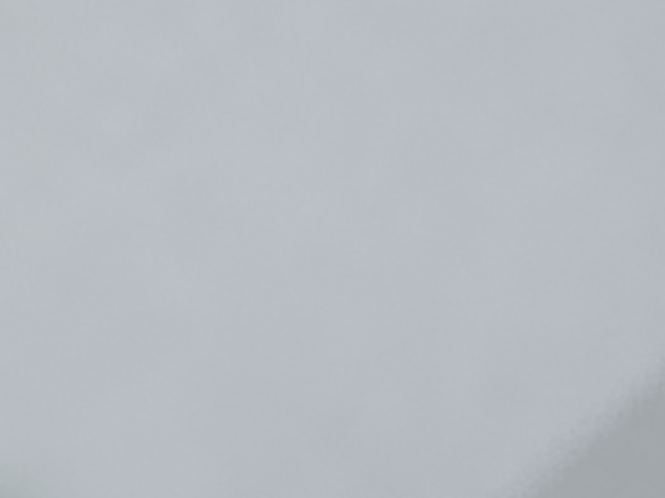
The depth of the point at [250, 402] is 137 millimetres.
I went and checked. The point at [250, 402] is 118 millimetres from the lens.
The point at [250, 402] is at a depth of 118 millimetres.
